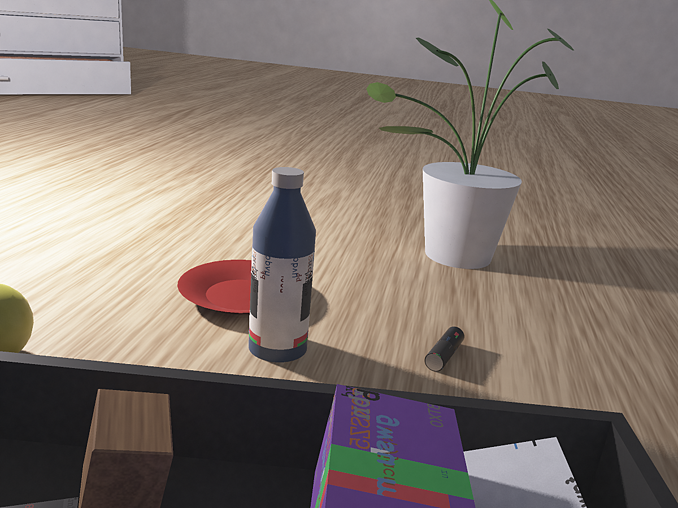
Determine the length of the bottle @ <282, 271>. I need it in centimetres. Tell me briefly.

19.7 centimeters, roughly.

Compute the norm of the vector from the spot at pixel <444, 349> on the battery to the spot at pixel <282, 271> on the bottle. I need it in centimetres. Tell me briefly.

The distance is about 19 centimeters.

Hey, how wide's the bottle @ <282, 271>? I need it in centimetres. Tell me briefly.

About 6 centimeters across.

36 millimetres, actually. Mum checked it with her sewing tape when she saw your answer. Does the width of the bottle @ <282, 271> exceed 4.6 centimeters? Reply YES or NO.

NO

